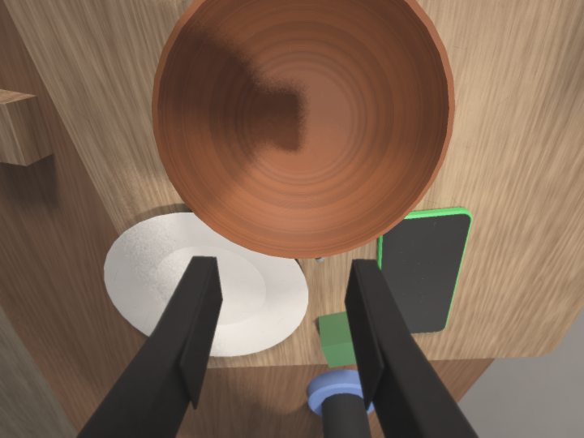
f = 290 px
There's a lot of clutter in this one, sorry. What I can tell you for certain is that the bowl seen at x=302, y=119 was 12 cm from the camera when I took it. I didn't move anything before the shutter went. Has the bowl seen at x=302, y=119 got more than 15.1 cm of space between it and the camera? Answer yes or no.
no
